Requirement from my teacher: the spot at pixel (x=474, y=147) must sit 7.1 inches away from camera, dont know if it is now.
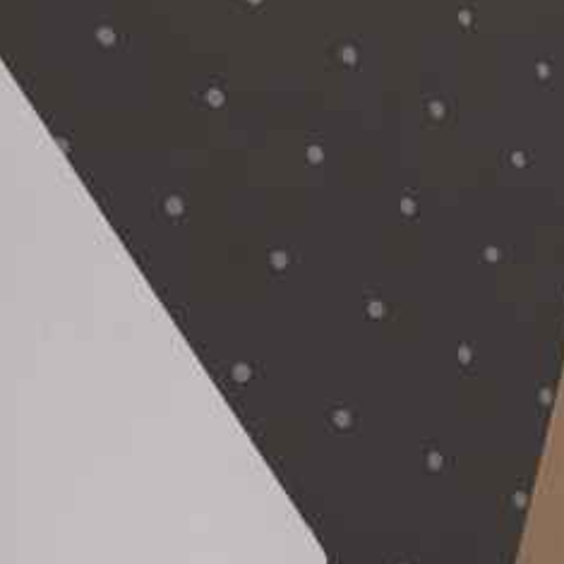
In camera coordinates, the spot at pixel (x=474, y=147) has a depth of 21.6 inches.
